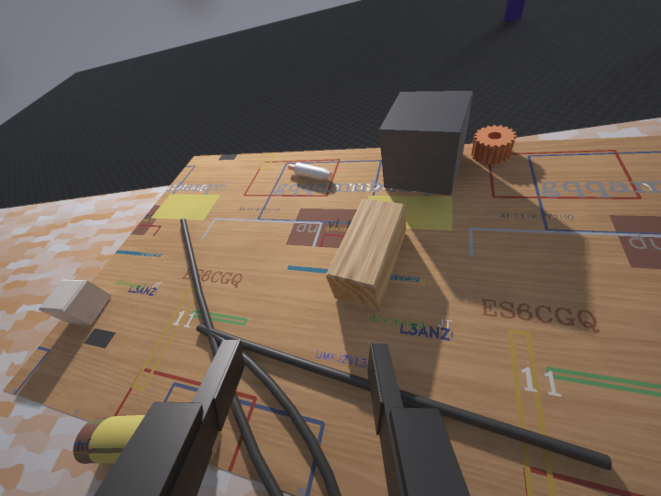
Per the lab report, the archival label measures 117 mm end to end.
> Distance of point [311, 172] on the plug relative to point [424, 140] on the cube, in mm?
105 mm
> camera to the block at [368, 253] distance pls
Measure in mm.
169 mm
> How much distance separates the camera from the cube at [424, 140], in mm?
196 mm
